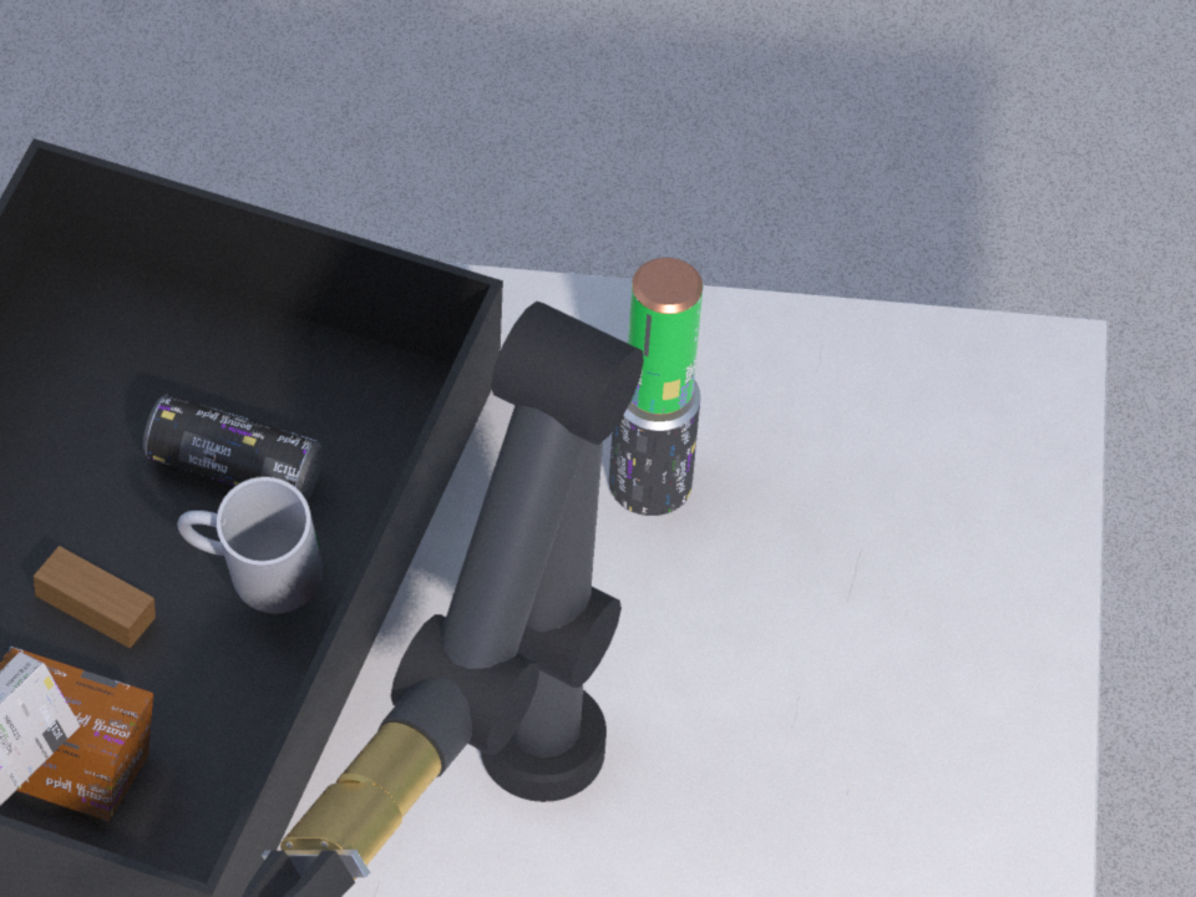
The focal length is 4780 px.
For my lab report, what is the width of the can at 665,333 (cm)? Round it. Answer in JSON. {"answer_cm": 5}
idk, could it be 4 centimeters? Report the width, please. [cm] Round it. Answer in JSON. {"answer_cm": 5}
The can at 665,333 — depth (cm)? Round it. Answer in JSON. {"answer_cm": 357}
